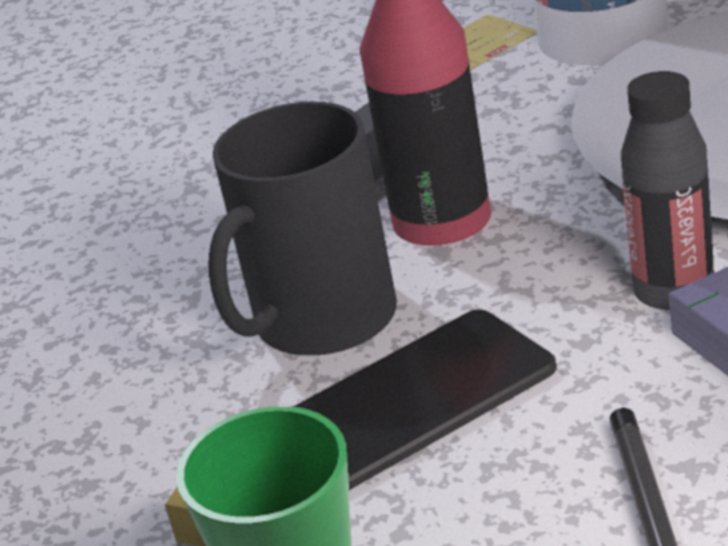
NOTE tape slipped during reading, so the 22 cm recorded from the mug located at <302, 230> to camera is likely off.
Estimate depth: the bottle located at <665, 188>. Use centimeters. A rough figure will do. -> 82 cm
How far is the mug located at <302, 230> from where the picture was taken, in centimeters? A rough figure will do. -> 83 cm
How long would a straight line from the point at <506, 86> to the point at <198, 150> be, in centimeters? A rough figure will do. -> 21 cm
